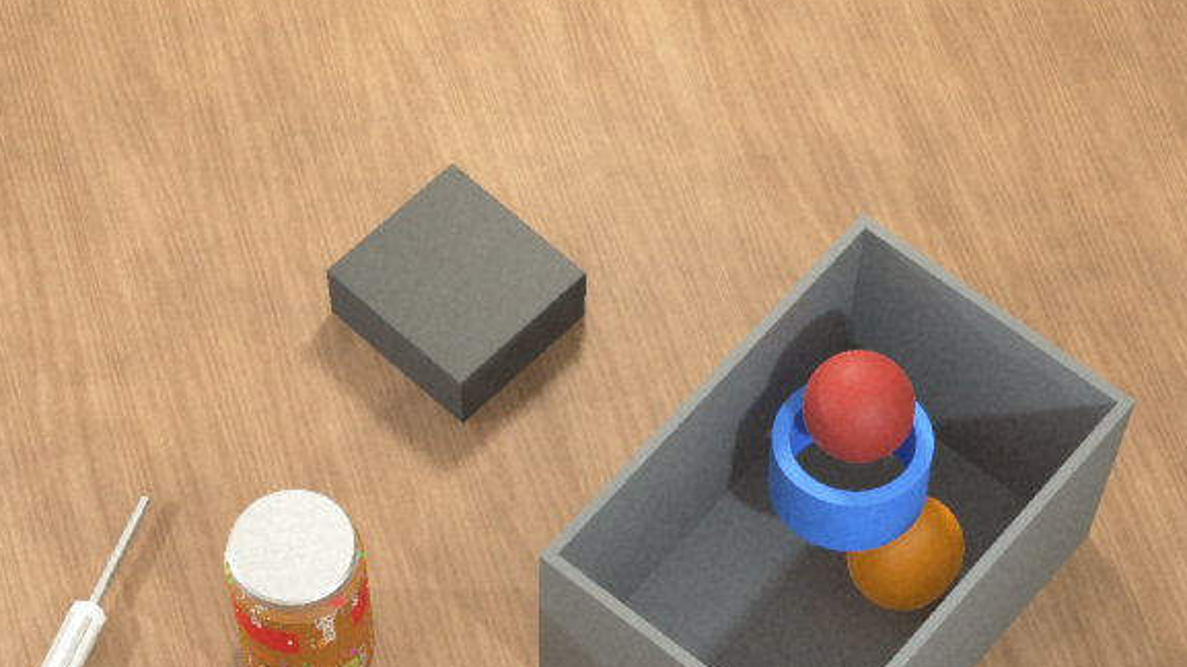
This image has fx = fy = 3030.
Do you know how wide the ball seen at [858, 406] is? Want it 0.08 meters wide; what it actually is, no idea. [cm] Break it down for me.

Distance ≈ 177.3 cm
Endpoints: (803, 406), (914, 406)
Span in pixels = 914 - 803 = 111 px
True span = distance · span in pixels / focal length = 177.3 · 111 / 3030 = 6.5 cm
